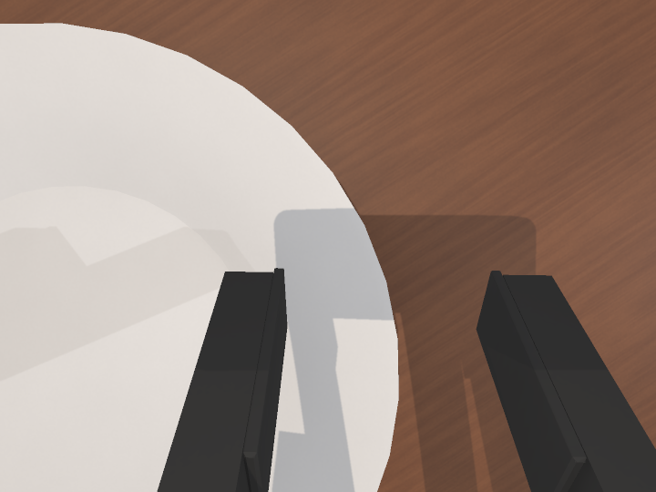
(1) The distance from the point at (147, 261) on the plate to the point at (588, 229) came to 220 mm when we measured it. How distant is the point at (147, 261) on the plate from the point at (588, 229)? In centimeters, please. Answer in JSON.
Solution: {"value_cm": 22}
